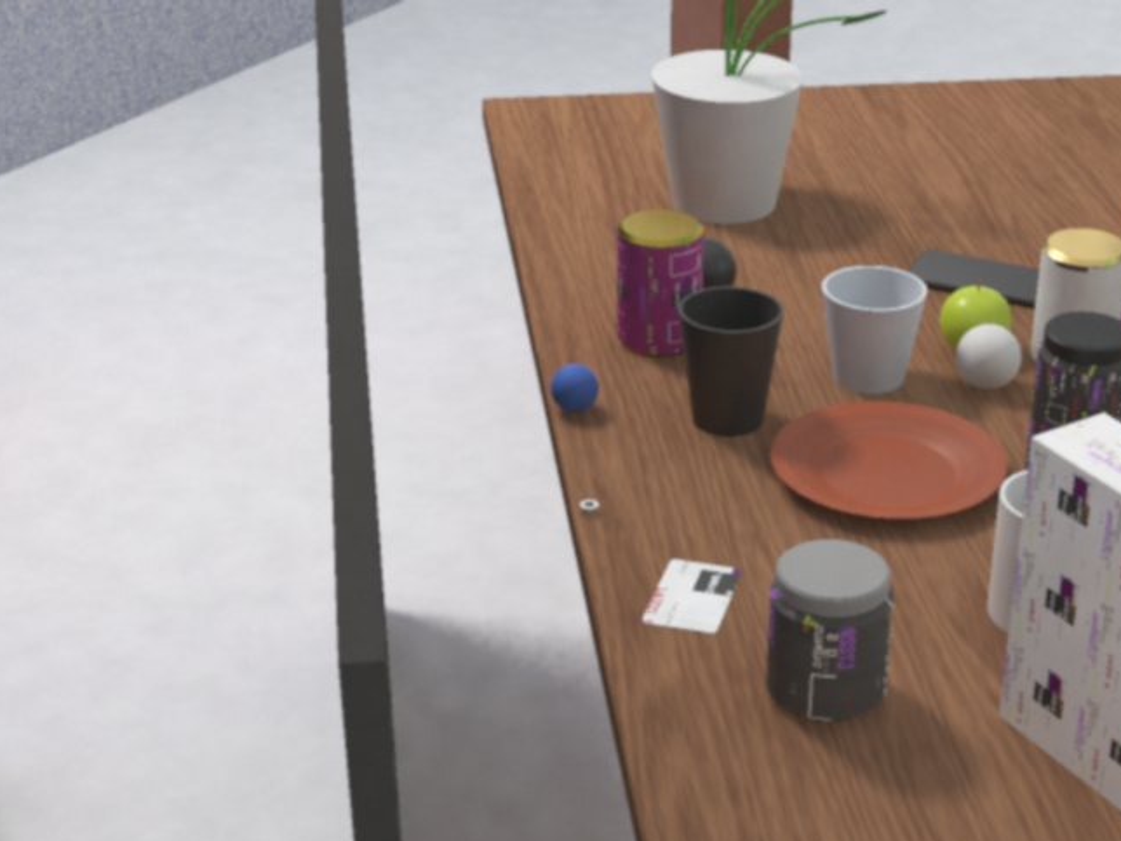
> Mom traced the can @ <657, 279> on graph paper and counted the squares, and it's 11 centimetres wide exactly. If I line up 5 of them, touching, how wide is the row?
55 centimetres.
